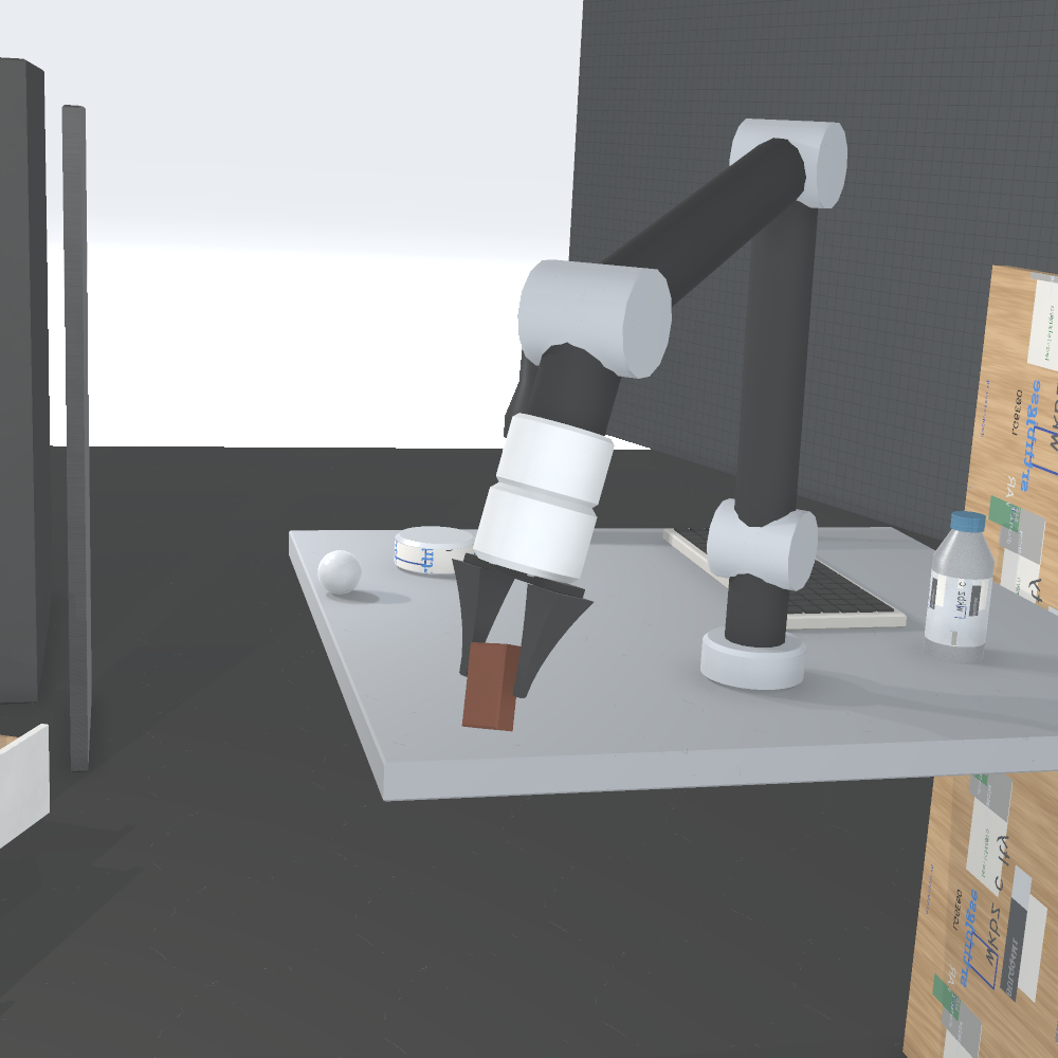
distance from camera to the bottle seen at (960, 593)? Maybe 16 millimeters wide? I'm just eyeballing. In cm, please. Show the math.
True span ~ 5.4 cm
Edges: (930, 583), (991, 590)
Apparent span = sqrt((991 - 930)**2 + (590 - 583)**2) = 61 px
Focal length ~ 1660 px
Distance from the camera = focal length * true span / apparent span = 1660 * 5.4 / 61 = 147.0 cm
